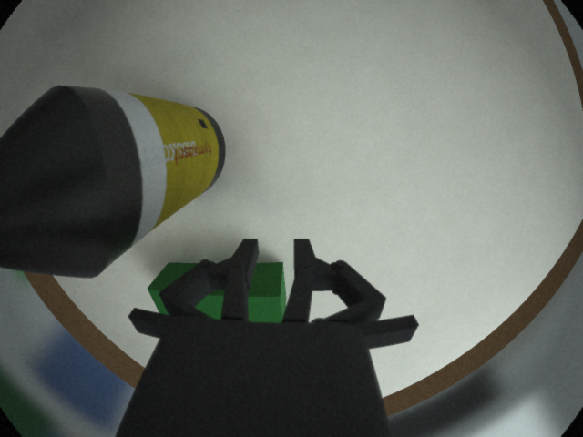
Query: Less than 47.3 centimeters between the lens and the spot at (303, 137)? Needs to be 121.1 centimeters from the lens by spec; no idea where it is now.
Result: Yes.
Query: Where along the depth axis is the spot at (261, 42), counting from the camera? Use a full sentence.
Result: Measured from the camera, the spot at (261, 42) is 11.2 centimeters away.
